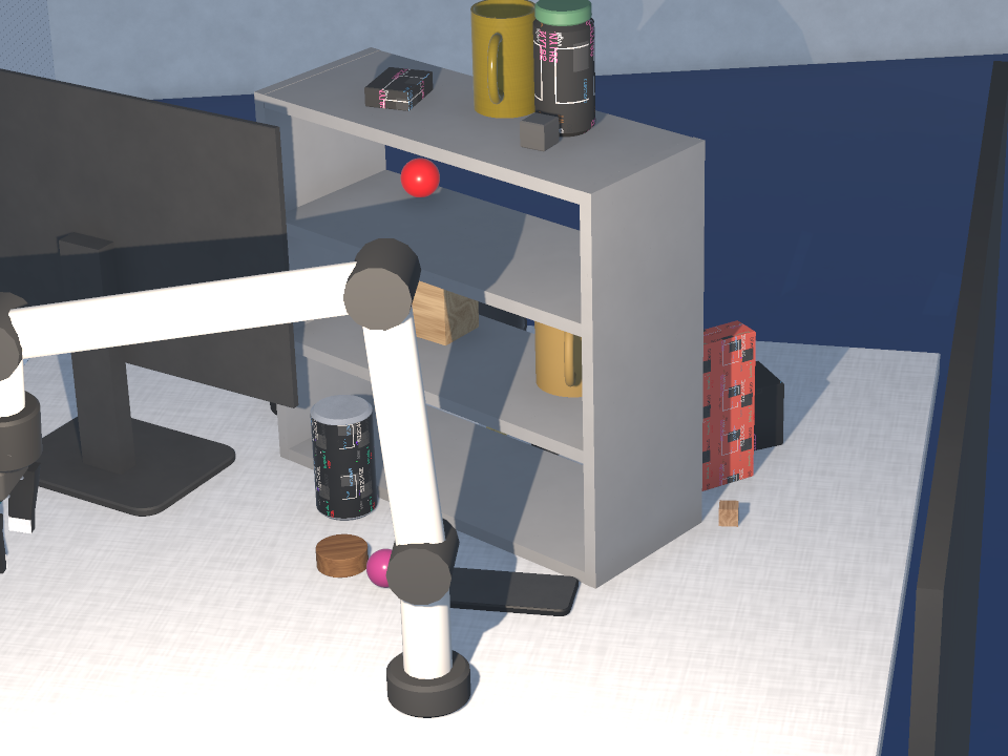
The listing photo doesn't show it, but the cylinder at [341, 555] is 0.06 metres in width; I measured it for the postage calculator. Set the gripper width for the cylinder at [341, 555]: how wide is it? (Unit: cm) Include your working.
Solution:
Real span ≈ 6.0 cm (your figure)
There's nothing to calculate: the width is 6.0 cm.
